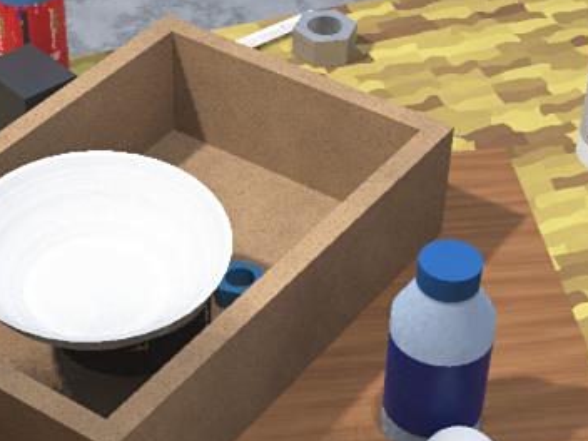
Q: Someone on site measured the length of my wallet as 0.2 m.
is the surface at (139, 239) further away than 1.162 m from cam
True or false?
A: false
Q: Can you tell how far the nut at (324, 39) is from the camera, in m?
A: 1.031 m
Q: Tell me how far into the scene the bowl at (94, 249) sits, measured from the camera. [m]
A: 0.814 m
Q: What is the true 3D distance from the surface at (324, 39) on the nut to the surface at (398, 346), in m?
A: 0.348 m
